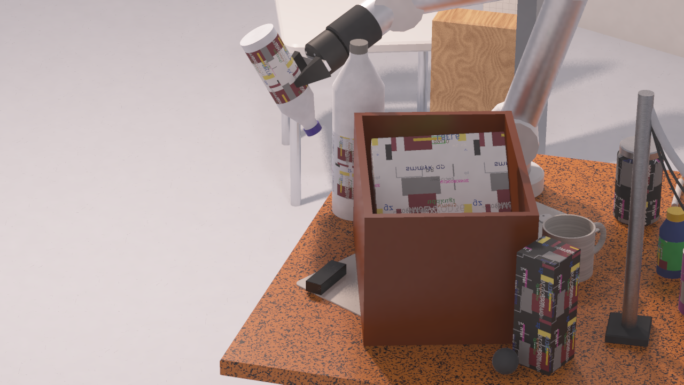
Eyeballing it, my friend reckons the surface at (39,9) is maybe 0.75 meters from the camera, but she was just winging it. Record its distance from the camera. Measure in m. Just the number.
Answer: 6.78
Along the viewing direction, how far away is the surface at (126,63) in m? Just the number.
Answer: 6.38
